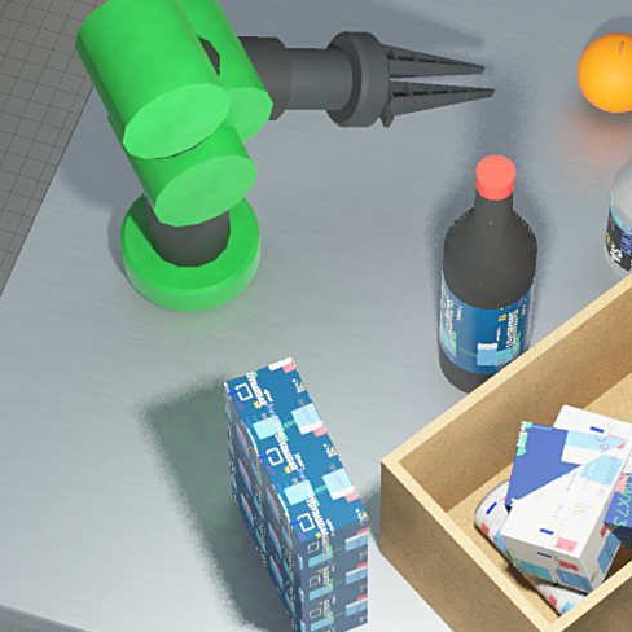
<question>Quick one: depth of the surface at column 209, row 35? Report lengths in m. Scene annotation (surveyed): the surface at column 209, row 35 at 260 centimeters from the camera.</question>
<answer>2.6 m</answer>
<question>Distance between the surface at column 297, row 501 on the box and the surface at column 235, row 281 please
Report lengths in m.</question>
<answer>0.34 m</answer>
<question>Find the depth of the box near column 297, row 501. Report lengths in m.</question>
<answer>2.45 m</answer>
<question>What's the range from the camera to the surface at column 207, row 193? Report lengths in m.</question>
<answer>2.62 m</answer>
